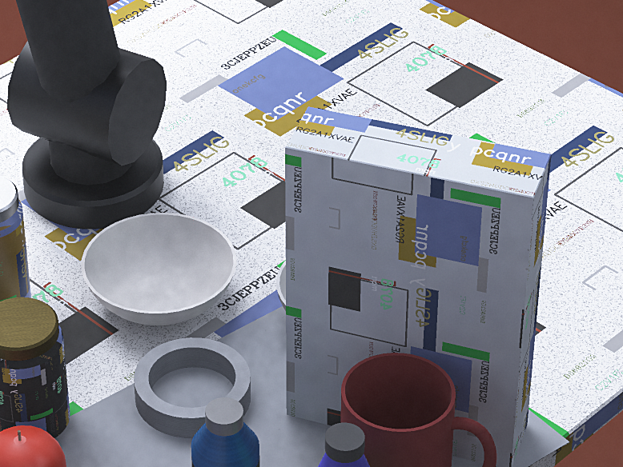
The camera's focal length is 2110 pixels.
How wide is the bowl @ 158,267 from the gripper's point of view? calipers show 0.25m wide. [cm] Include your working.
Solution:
Actual span ≈ 25.0 cm (given)
There's nothing to calculate: the width is 25.0 cm.
